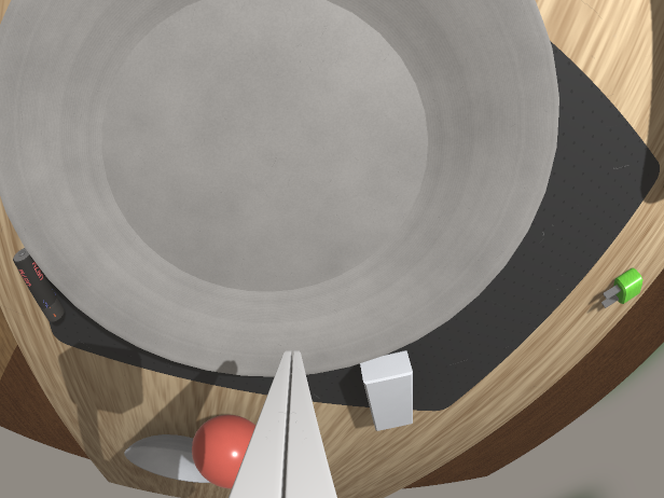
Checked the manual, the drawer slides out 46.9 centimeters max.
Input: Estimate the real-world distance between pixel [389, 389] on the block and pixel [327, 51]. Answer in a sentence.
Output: The Euclidean distance from pixel [389, 389] on the block to pixel [327, 51] measures 21 centimeters.
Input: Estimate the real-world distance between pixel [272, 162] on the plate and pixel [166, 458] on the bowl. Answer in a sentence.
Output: The distance from pixel [272, 162] on the plate to pixel [166, 458] on the bowl is 38.4 centimeters.
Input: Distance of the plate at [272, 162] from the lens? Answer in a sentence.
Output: The distance between the lens and the plate at [272, 162] is 13.9 centimeters.
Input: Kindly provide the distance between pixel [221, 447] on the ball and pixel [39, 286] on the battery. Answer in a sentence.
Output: From pixel [221, 447] on the ball to pixel [39, 286] on the battery it is 17.4 centimeters.
